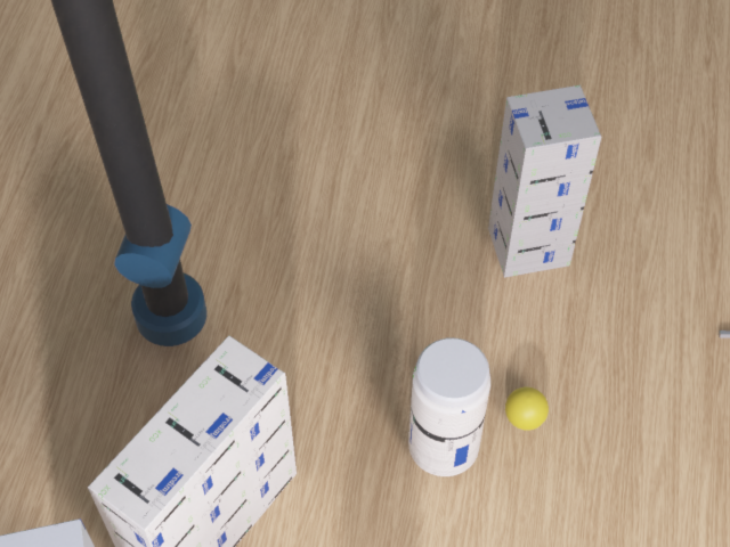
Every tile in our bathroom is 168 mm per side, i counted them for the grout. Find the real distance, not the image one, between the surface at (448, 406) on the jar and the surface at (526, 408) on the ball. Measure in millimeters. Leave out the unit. 137
